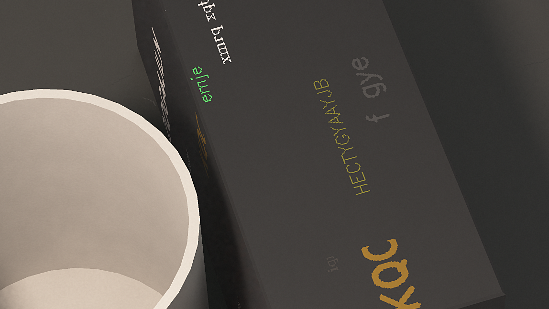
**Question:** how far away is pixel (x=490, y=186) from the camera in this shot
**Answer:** Looks like 0.825 m.

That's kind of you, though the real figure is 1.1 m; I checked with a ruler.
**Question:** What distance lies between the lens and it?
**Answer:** The depth is 1.1 m.

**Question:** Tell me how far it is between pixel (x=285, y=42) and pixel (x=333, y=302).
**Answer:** It comes to 0.118 m.

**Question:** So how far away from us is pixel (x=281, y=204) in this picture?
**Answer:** The camera is 0.951 m from pixel (x=281, y=204).

